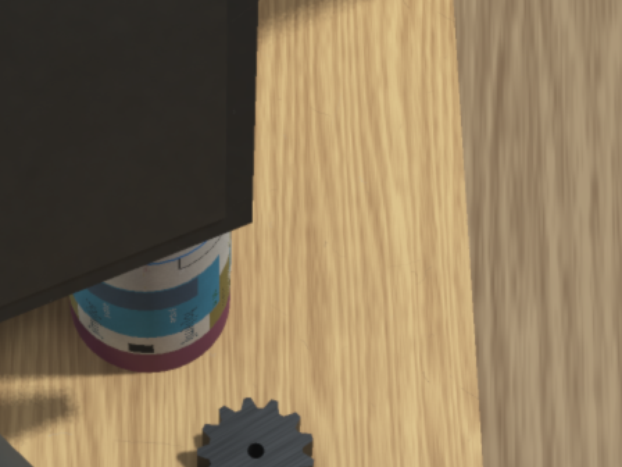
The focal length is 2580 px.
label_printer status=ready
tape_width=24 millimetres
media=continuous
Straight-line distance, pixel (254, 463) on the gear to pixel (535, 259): 764 millimetres.
